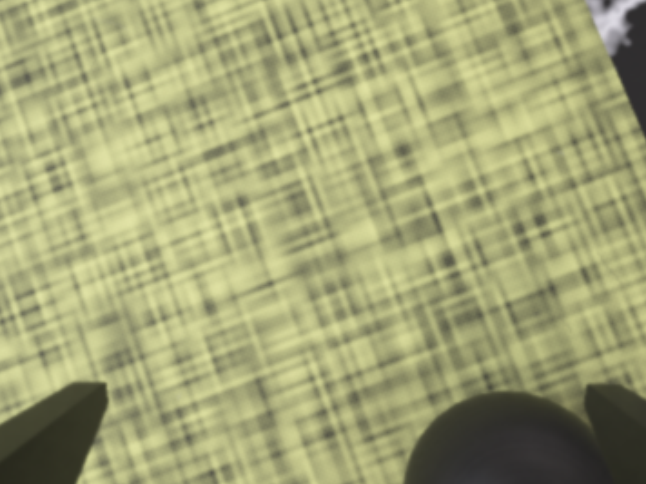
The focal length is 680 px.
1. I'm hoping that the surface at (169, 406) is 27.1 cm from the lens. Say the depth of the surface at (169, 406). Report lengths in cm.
21.5 cm
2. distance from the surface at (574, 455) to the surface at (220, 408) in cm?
10.7 cm
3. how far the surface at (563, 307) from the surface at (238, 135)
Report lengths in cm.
11.5 cm
